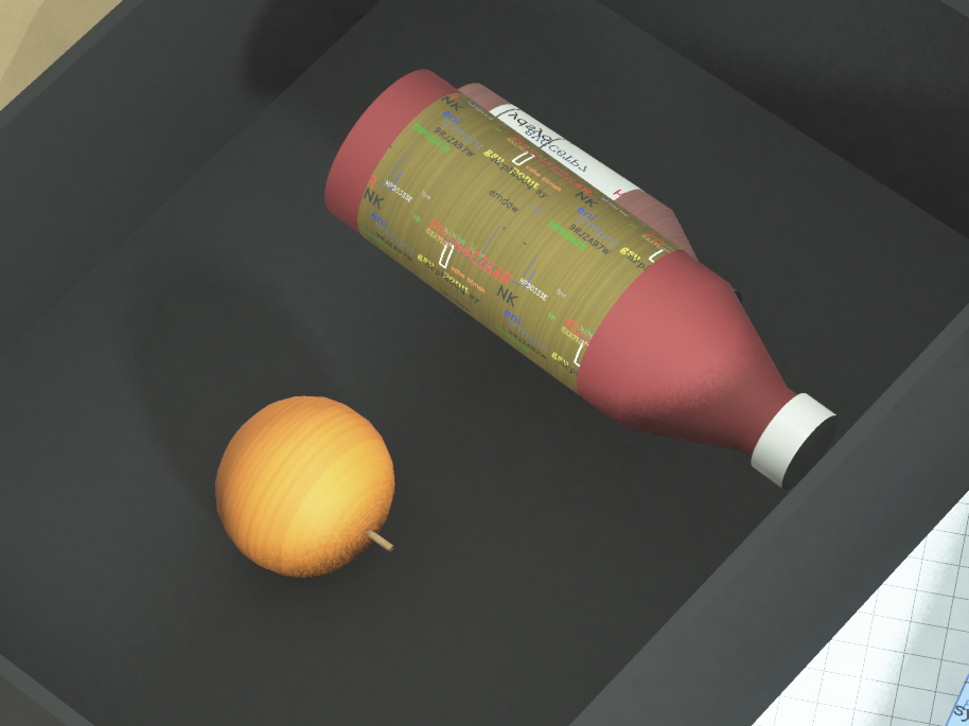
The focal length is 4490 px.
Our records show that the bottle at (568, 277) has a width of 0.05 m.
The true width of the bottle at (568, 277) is 0.05 m.
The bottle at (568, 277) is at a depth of 1.26 m.
